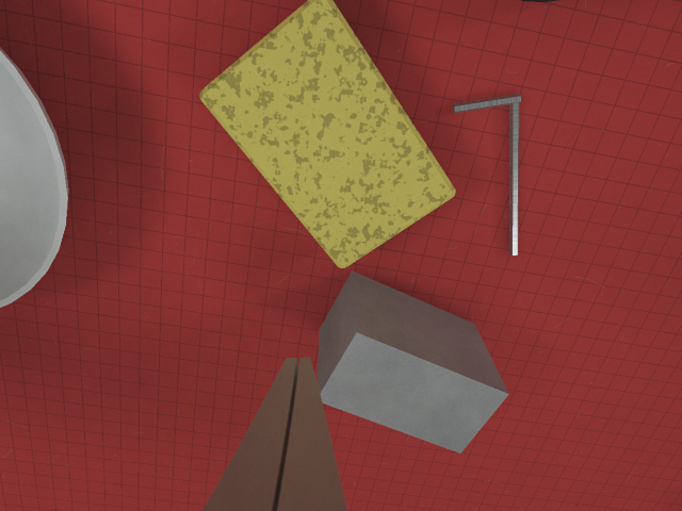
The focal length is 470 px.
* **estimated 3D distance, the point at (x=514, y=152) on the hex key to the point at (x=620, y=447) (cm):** 23
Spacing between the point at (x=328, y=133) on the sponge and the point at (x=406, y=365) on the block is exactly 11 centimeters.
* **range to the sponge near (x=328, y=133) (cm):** 20.1
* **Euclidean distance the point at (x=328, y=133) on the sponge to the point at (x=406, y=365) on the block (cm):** 11
